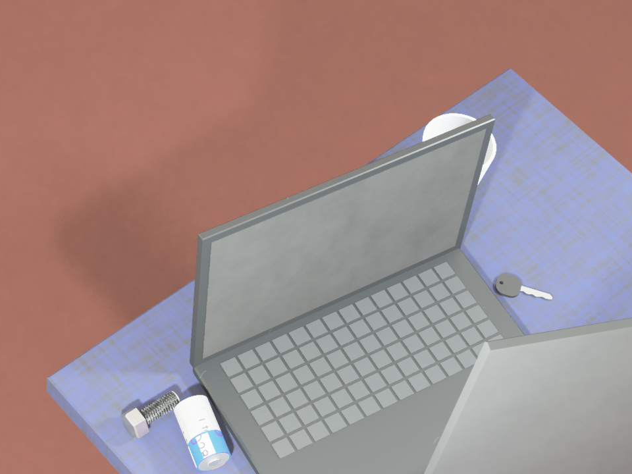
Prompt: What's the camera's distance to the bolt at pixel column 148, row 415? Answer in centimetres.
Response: Approximately 141.9 centimetres.

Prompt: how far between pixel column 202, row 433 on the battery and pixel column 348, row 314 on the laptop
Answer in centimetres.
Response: Approximately 20.5 centimetres.

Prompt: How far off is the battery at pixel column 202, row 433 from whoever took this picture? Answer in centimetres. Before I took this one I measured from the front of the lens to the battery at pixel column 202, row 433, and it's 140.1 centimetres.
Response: 140.1 centimetres.

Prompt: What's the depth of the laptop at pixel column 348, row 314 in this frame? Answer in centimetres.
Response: Approximately 152 centimetres.

